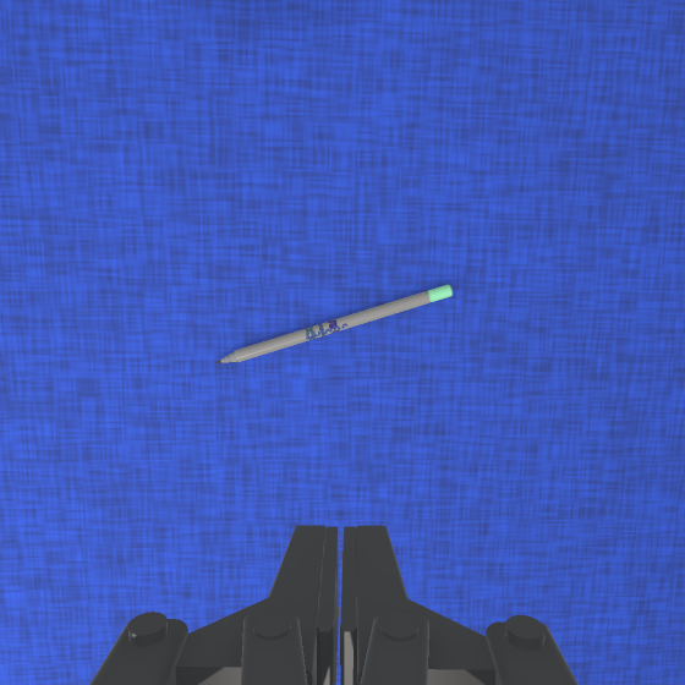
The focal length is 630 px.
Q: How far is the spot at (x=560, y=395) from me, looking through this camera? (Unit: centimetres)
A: 39.9cm.
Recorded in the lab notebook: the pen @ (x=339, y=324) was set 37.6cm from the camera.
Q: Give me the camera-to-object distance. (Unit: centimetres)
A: 37.6cm.
